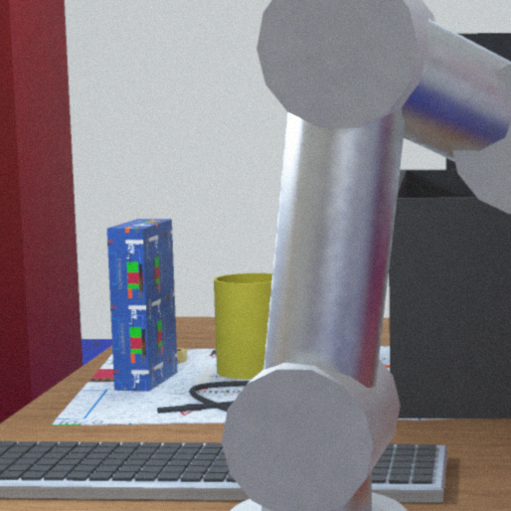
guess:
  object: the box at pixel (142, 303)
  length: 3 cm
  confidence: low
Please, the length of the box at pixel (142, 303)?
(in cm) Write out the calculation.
Distance from the camera ≈ 151.4 cm
Opposite edges: (139, 219), (146, 390)
Size in pixels = √((146 - 139)² + (390 - 219)²) = 171 px
Focal length ≈ 1390 px
Real size = distance from the camera · size in pixels / focal length = 151.4 · 171 / 1390 = 18.6 cm
